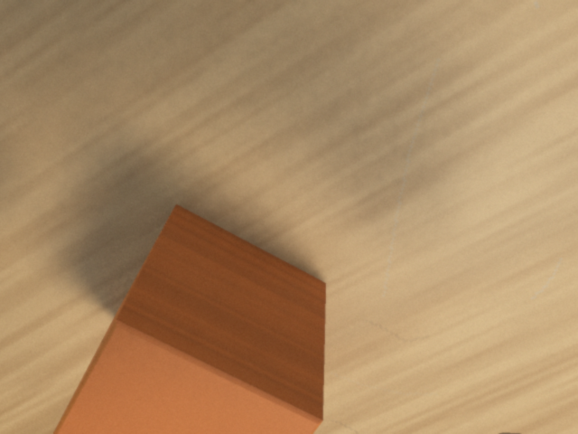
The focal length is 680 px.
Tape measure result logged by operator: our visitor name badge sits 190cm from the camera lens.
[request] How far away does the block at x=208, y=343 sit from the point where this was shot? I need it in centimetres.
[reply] 11.3cm
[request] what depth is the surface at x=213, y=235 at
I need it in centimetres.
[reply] 14.3cm
